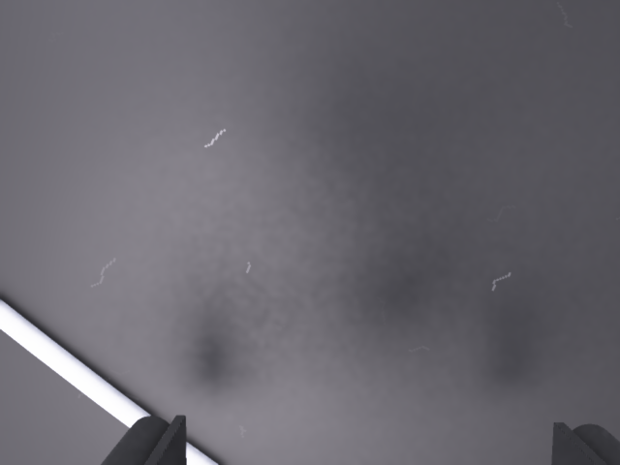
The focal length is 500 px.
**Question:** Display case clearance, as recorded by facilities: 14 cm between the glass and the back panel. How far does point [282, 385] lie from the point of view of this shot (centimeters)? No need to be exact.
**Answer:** around 15 cm

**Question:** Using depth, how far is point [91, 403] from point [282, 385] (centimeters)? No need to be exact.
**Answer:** around 6 cm

